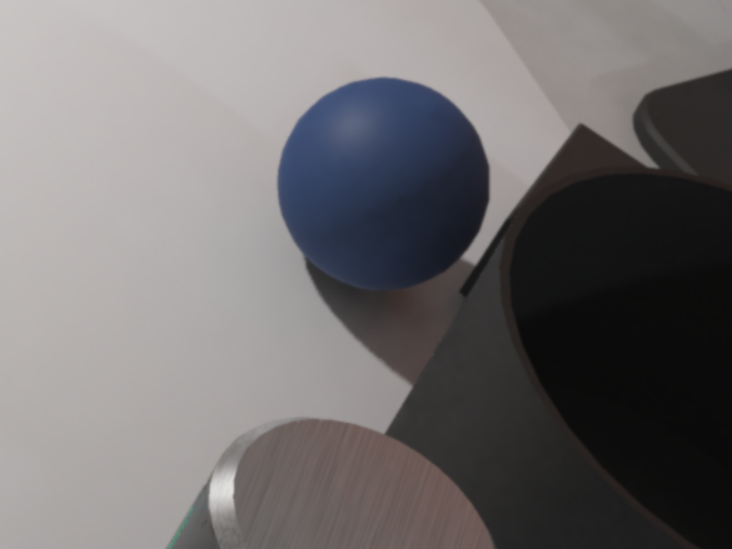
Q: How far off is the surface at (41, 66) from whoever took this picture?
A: 32.6 inches.
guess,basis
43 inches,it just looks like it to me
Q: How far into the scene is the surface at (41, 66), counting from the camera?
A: 32.6 inches.
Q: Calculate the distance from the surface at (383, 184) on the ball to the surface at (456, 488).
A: 7.5 inches.
